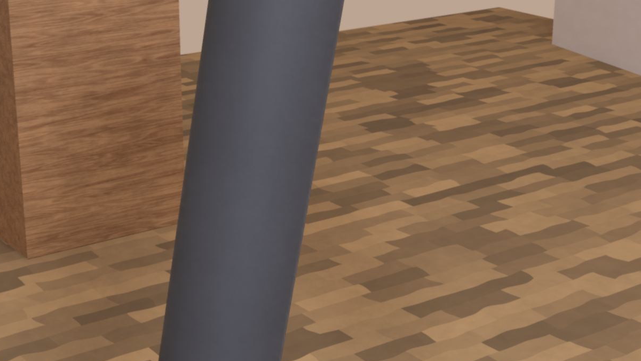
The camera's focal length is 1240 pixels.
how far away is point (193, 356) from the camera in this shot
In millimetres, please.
663
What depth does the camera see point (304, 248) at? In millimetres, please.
3352
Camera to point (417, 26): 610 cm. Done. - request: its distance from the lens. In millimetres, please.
6100
